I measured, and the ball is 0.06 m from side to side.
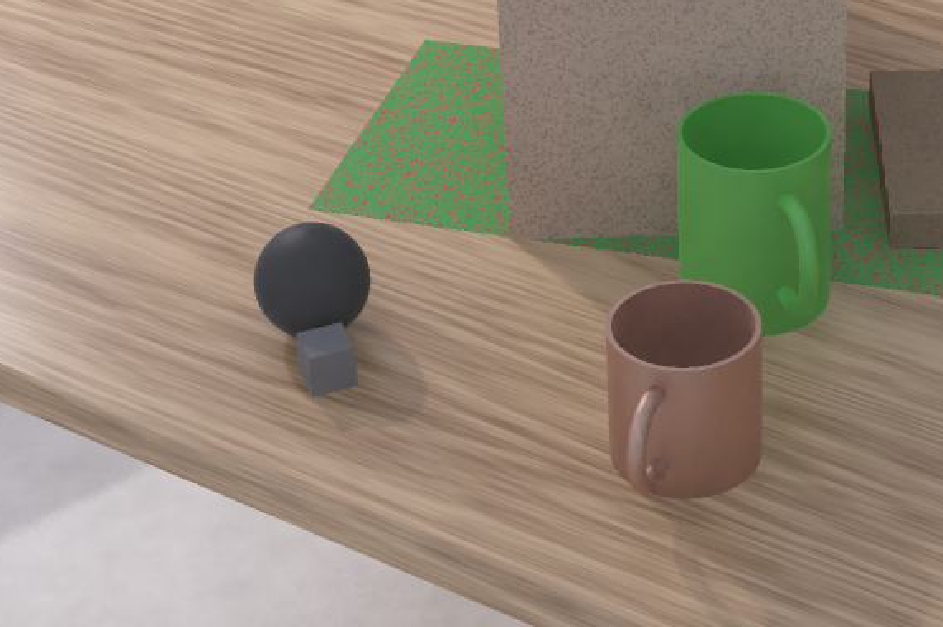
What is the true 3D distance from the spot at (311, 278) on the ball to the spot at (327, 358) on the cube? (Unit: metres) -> The distance from the spot at (311, 278) on the ball to the spot at (327, 358) on the cube is 0.04 m.
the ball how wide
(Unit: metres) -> Edge to edge, the ball spans 0.06 m.
